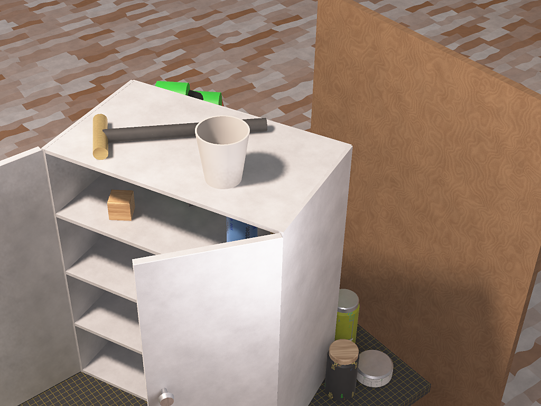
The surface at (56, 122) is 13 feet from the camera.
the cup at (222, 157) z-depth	5 feet
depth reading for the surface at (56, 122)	13 feet
